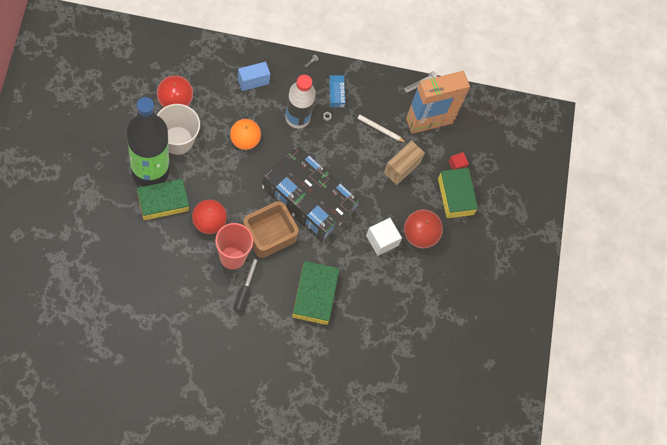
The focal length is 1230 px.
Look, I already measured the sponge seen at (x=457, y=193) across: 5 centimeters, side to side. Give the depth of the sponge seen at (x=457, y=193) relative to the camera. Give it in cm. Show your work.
Actual size = 5.0 cm (given)
Endpoints: (442, 196), (473, 189)
Size in the image = √((473 - 442)² + (196 - 189)²) = 32 px
Depth = focal length × actual size / size in the image = 1230 × 5.0 / 32 = 192.2 cm
